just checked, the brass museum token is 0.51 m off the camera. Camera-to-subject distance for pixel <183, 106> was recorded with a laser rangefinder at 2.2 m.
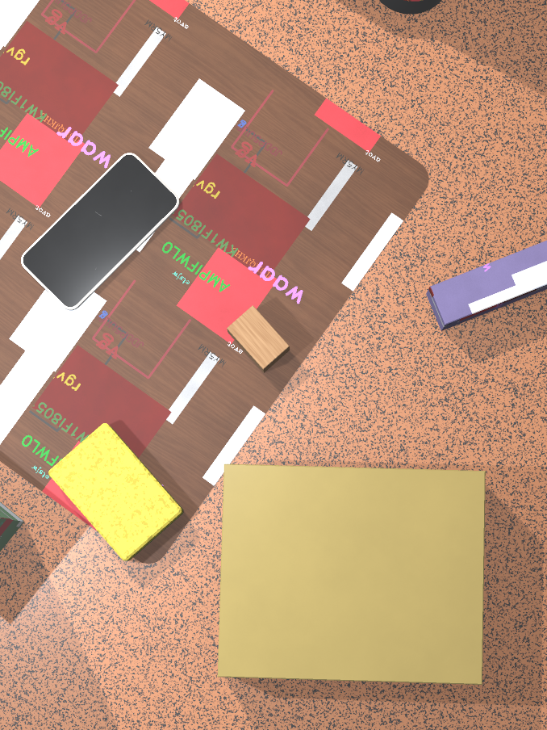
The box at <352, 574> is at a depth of 2.04 m.
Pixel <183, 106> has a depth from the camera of 2.2 m.
